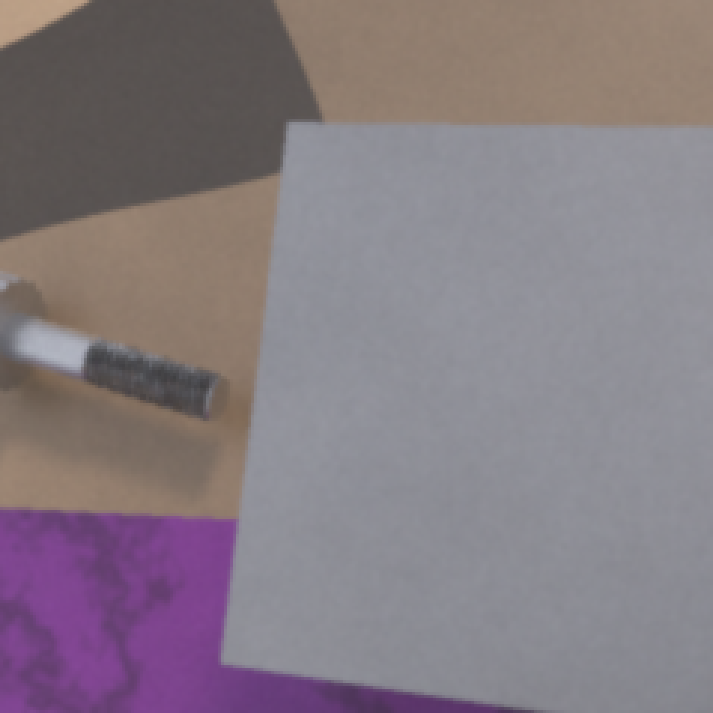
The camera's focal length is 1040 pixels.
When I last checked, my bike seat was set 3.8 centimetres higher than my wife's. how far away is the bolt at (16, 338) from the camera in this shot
~12.8 centimetres.
